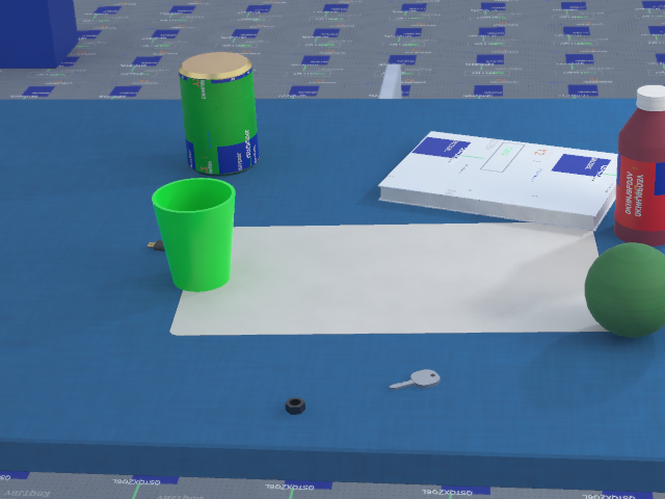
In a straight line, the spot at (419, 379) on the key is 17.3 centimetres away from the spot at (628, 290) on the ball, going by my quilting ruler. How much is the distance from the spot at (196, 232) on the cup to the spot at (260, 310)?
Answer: Around 8.4 centimetres
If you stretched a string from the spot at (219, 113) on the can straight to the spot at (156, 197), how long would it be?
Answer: Around 22 centimetres
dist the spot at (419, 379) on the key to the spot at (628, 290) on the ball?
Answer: 17.3 centimetres
